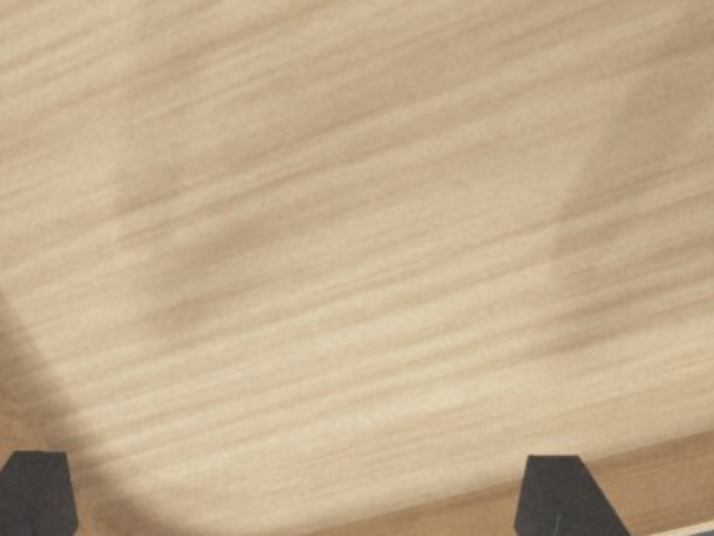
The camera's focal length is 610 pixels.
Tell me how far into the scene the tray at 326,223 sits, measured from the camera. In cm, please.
13.8 centimetres
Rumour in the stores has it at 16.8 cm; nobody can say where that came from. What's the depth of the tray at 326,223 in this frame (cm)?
13.8 centimetres
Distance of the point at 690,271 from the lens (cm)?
14.6 centimetres
